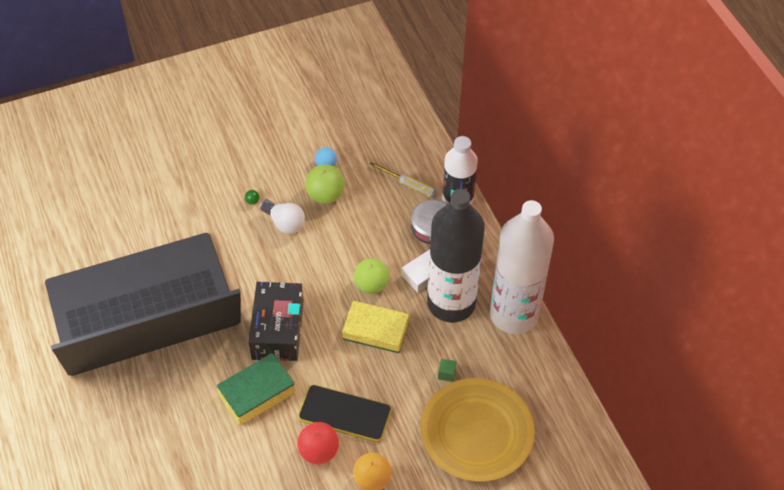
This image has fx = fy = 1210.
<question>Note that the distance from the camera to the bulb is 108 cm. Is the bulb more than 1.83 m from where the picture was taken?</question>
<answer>No</answer>
